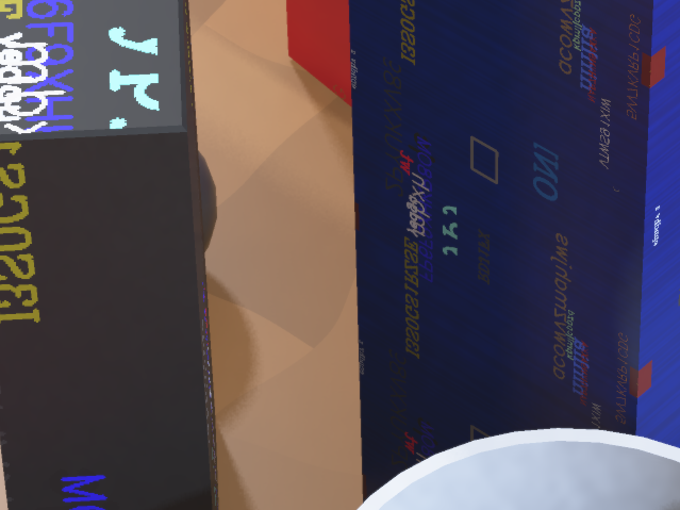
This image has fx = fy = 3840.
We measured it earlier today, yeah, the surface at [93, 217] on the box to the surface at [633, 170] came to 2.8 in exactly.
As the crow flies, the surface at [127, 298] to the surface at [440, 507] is 2 in.
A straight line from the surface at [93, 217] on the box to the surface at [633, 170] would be 2.8 in long.
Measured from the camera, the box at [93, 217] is 19.9 in away.
